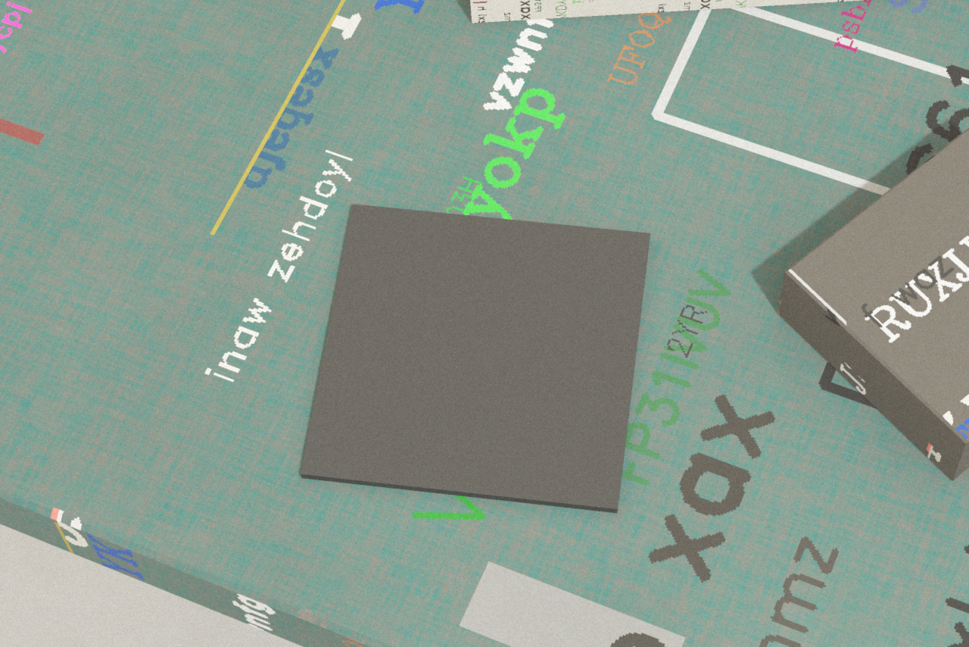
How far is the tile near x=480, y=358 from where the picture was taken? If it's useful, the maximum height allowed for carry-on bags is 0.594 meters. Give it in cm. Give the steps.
Actual size: about 9.5 cm
Opposite edges: (327, 339), (633, 373)
Apparent size = sqrt((633 - 327)^2 + (373 - 339)^2) = 308 px
Focal length: about 2210 px
Depth = focal length * actual size / apparent size = 2210 * 9.5 / 308 = 68.2 cm
